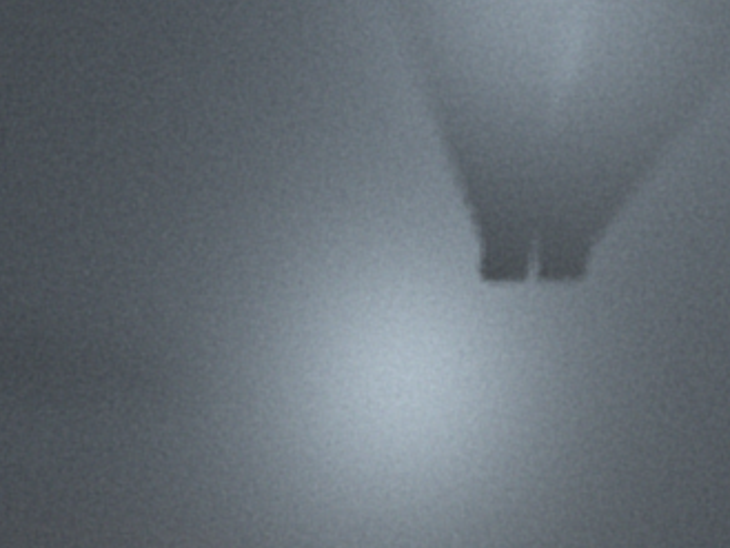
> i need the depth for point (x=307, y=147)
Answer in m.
0.149
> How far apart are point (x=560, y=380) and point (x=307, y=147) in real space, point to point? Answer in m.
0.062
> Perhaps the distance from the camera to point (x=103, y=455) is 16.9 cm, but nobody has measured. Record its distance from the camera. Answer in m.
0.174
